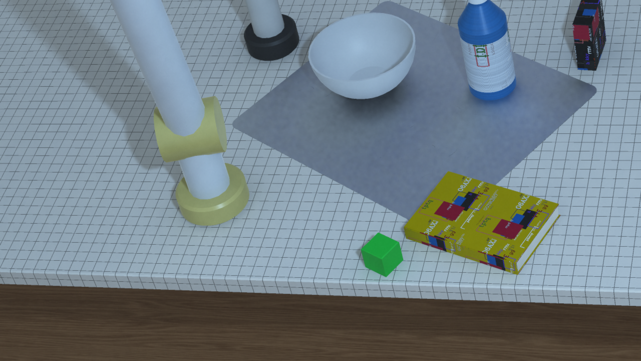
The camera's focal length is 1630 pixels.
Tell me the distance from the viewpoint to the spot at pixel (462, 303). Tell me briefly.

Roughly 2.96 metres.

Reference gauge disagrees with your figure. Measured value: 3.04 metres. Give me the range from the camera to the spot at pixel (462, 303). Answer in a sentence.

The camera is 3.04 metres from the spot at pixel (462, 303).

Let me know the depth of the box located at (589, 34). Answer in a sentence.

That's 2.4 metres.

